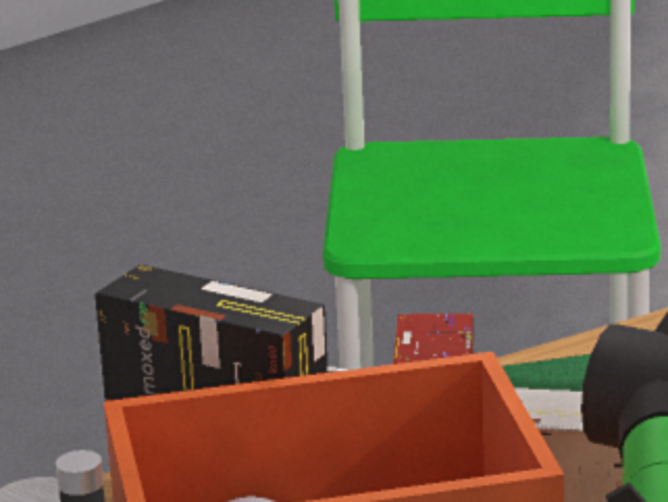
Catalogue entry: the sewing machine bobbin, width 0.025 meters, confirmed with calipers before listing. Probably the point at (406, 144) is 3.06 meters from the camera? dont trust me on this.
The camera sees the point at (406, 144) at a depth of 3.47 meters.
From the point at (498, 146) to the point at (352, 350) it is 0.45 meters.
